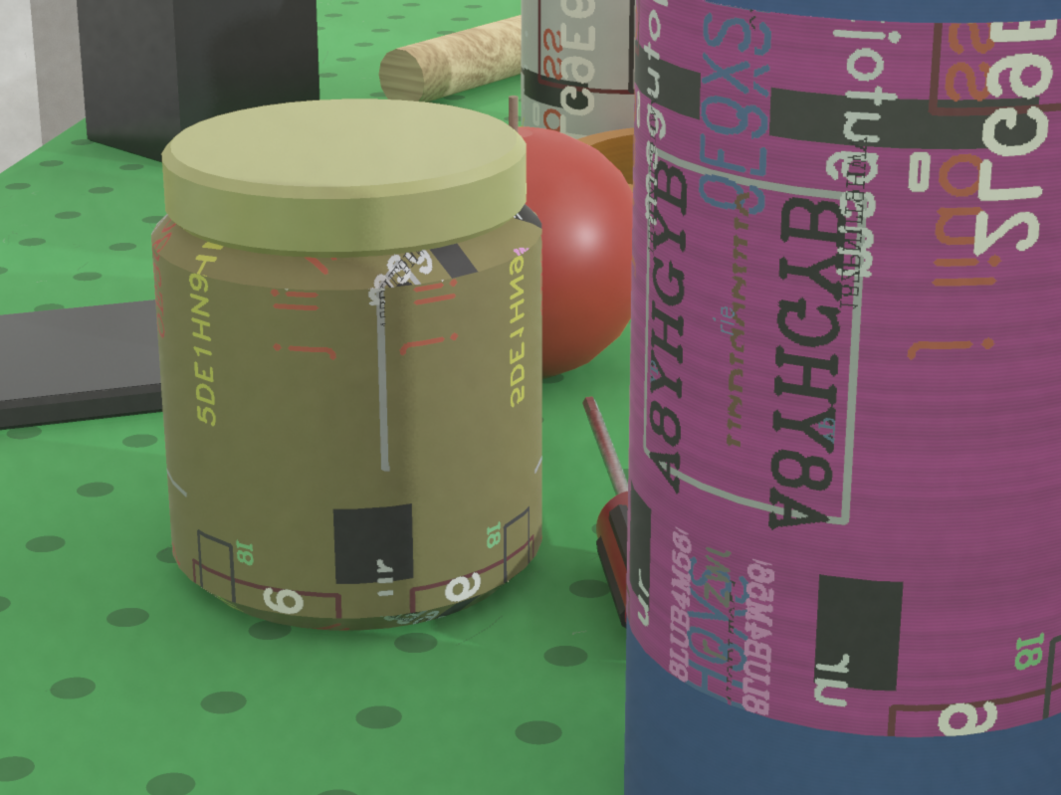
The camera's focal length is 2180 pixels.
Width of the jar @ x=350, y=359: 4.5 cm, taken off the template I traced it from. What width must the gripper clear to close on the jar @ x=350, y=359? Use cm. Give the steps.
True span = 4.5 cm (from the question)
Answer: 4.5 cm
